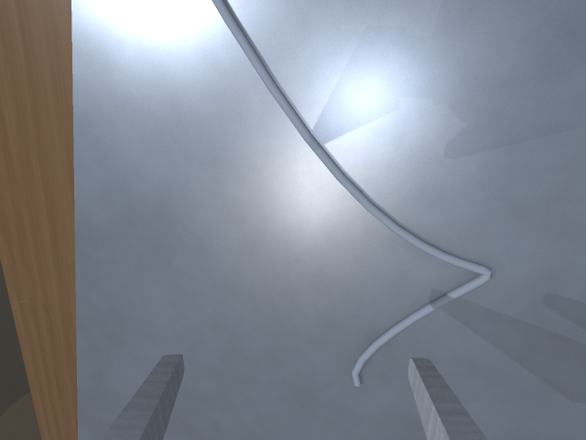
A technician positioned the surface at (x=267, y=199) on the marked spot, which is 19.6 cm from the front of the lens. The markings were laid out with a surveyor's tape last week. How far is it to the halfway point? 9.8 cm
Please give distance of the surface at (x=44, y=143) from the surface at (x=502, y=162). About 23.5 cm
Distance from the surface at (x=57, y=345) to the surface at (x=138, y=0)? About 23.1 cm
